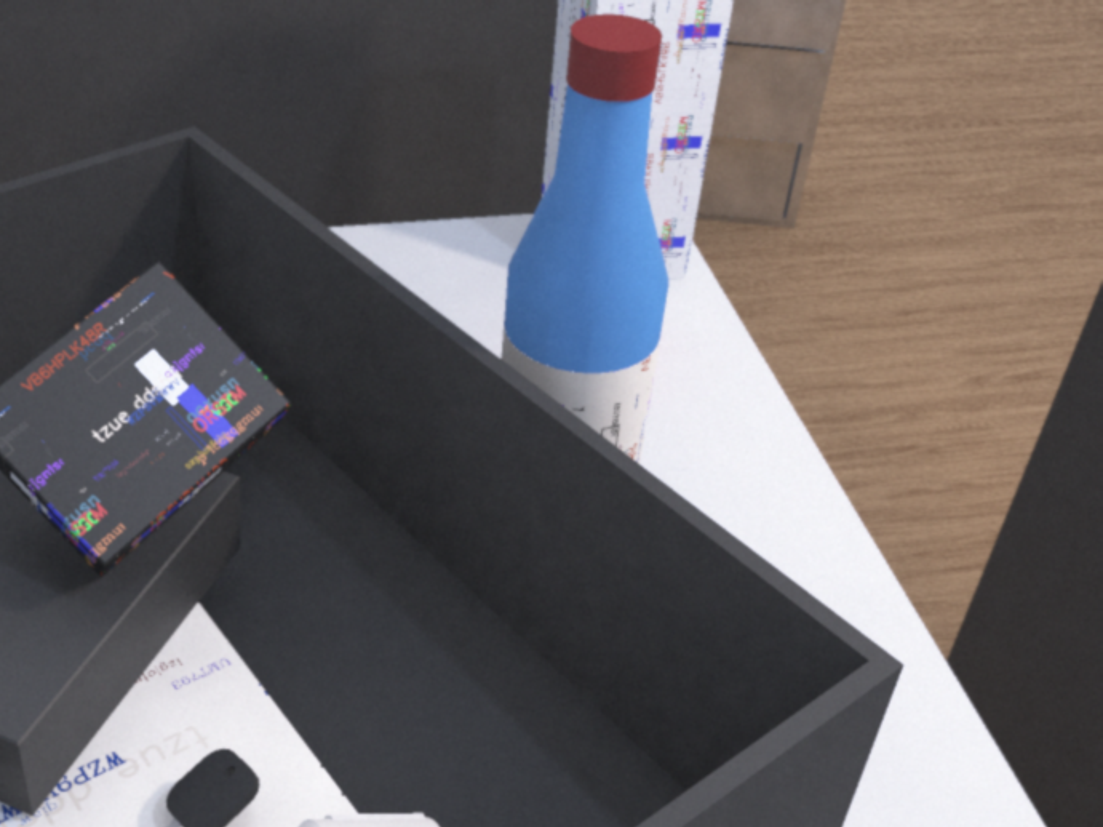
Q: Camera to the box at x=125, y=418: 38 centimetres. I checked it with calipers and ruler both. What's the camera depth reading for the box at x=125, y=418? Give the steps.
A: Depth ~ 38.0 cm (your figure)
Answer: 38.0 cm
